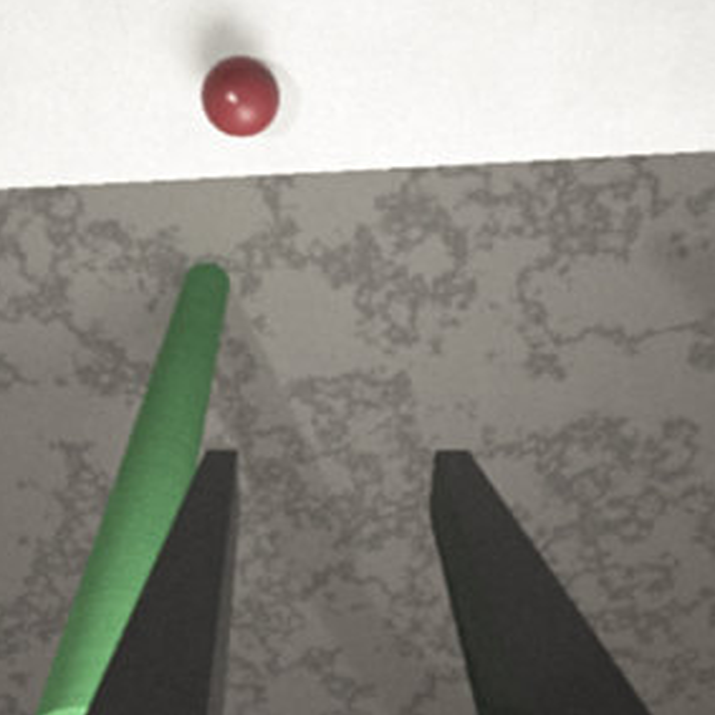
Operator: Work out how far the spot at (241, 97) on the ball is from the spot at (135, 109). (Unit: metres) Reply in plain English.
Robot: They're about 0.072 m apart.
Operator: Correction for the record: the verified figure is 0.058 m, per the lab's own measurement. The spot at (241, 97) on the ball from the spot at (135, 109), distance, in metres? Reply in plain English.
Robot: Using the given value, 0.058 m.
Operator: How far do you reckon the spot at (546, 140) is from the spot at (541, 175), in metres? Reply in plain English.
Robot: Straight line: 0.774 m.
